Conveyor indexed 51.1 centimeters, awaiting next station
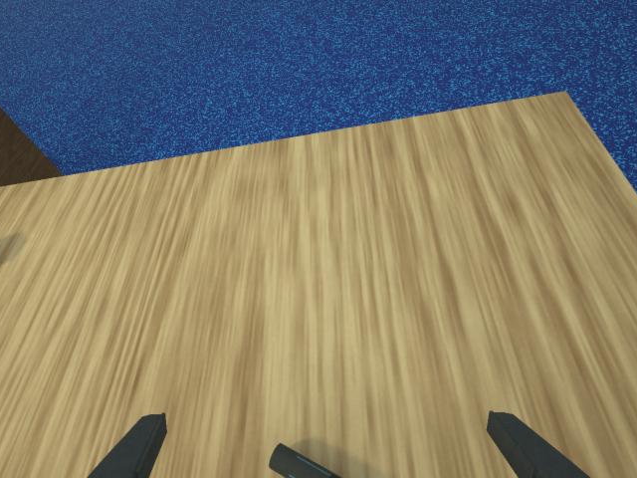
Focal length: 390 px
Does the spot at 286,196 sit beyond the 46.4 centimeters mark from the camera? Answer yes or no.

No

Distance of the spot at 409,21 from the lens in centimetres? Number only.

183.6

